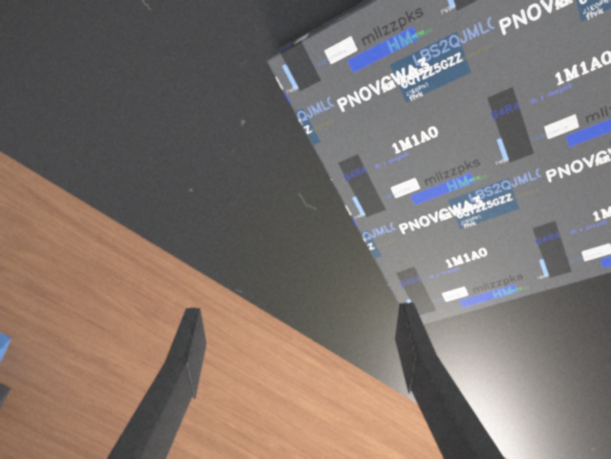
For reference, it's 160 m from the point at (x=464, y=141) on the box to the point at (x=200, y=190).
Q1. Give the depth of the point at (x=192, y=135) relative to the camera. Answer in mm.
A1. 268 mm.

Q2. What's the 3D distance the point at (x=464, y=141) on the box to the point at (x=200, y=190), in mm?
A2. It looks closer to 156 mm, so I'd double-check that 160 m.

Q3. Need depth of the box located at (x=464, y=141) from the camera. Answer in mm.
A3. 224 mm.

